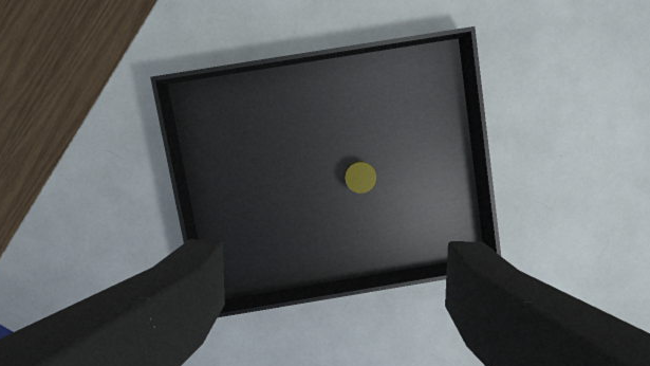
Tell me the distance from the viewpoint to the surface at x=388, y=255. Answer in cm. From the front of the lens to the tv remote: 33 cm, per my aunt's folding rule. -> 47.1 centimetres from the camera.
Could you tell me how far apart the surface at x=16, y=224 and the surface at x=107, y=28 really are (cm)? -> Straight line: 57.7 centimetres.
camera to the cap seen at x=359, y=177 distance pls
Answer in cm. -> That's 44.1 centimetres.
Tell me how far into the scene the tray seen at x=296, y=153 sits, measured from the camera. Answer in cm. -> Close to 45.5 centimetres.
